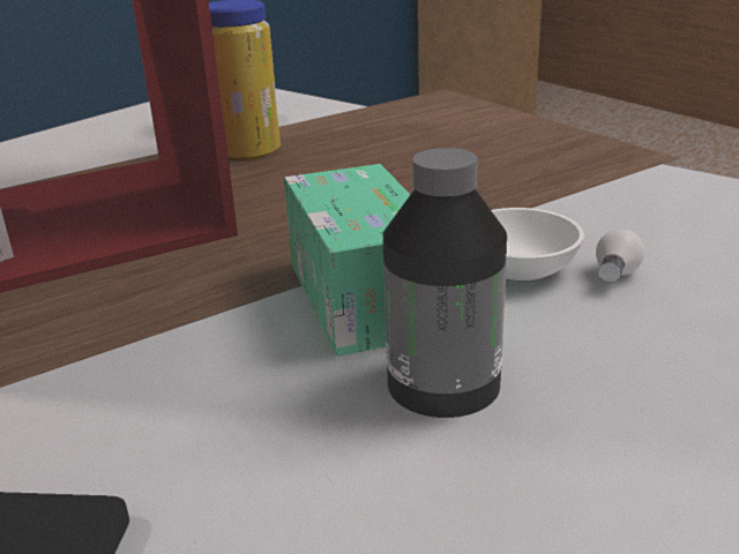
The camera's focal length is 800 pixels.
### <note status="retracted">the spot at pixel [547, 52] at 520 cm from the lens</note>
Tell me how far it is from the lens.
426.4 cm

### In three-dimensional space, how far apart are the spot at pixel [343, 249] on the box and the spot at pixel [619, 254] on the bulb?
19.2 cm

